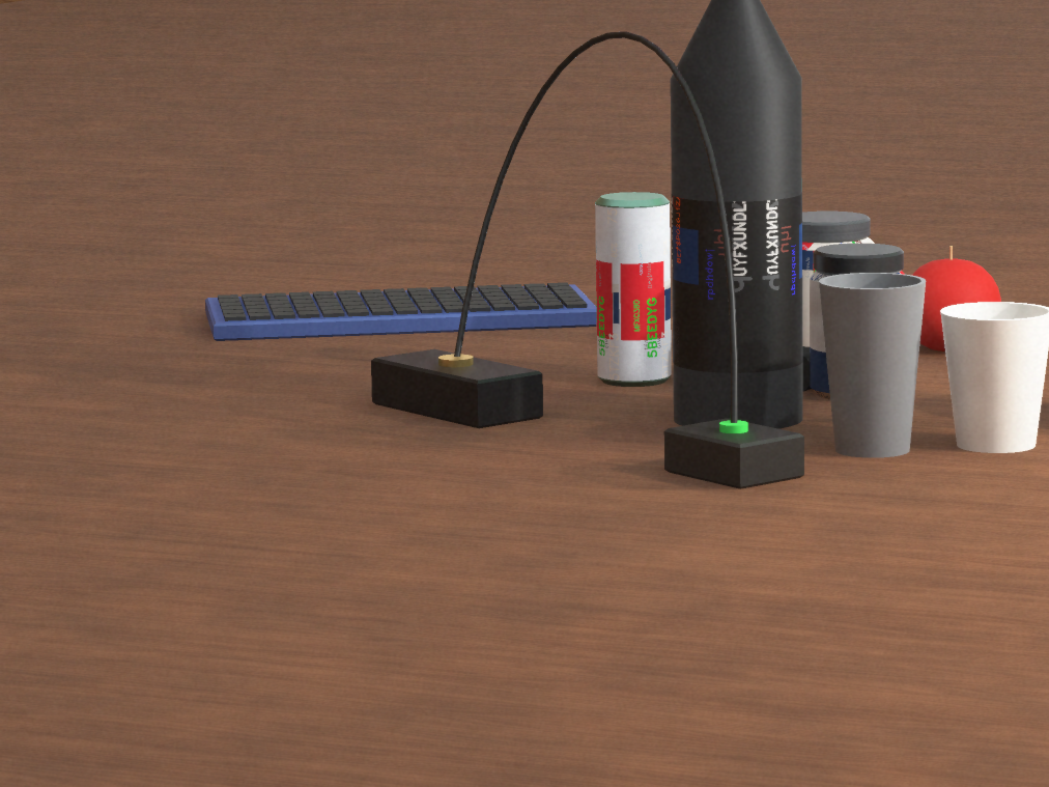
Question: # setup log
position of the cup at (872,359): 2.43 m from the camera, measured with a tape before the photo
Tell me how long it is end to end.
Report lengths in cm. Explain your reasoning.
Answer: Distance from the camera ≈ 243.0 cm (from the question)
Edges: (872, 273), (872, 457)
Apparent size = 457 - 273 = 184 px
Focal length ≈ 3750 px
Physical size = distance from the camera × apparent size / focal length = 243.0 × 184 / 3750 = 11.9 cm
